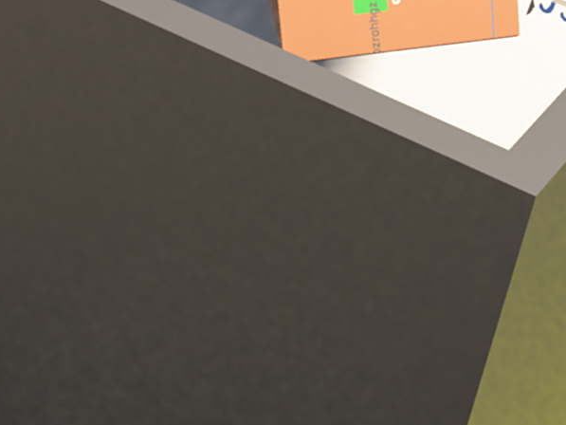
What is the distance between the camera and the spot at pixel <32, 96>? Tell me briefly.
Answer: Roughly 24.2 inches.
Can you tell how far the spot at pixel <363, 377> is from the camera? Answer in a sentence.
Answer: It's 23.8 inches away.
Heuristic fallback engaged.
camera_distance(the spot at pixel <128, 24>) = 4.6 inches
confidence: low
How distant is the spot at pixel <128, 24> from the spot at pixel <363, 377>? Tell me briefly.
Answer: Roughly 4.2 inches.
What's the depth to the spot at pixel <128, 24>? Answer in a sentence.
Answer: It's about 23.2 inches away.
